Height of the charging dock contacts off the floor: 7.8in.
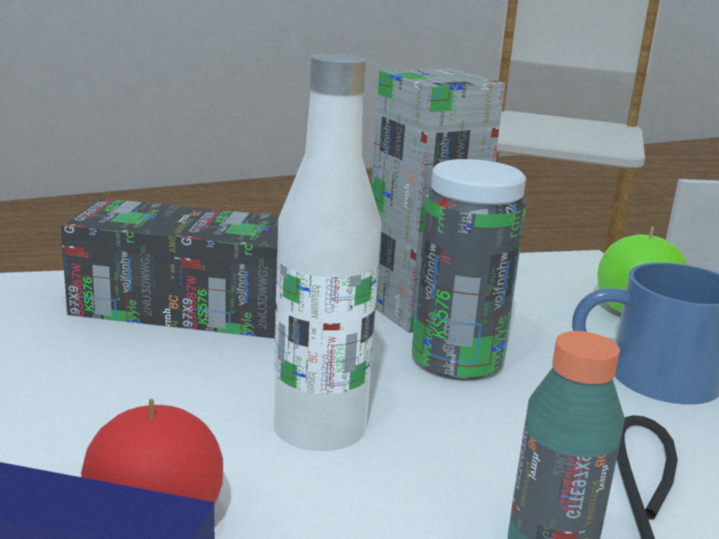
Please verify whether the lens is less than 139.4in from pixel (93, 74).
Yes

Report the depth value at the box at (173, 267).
Roughly 25.5in from the viewpoint.

